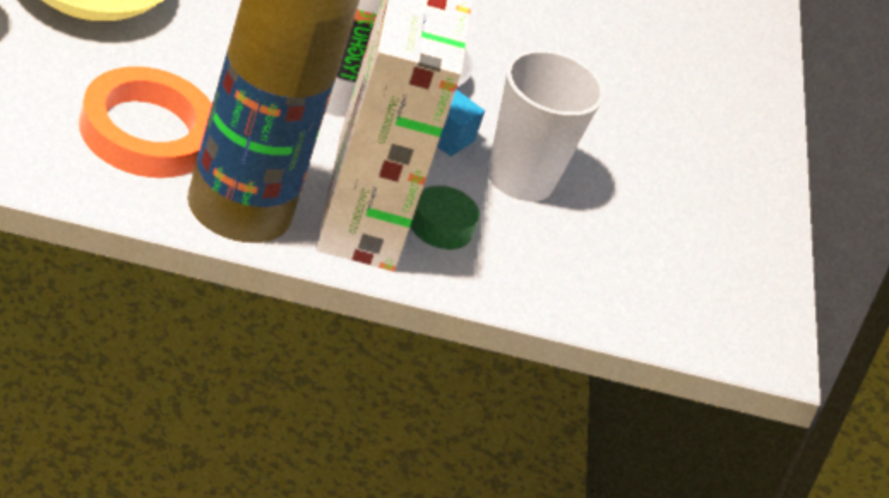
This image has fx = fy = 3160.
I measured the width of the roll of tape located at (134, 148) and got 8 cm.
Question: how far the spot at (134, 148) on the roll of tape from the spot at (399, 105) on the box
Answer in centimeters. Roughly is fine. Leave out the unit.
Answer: 19

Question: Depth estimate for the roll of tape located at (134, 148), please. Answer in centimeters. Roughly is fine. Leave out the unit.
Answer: 206

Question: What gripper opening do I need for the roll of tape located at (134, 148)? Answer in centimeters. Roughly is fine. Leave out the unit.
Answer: 8

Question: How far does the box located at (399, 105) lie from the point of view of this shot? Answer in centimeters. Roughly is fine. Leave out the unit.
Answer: 196

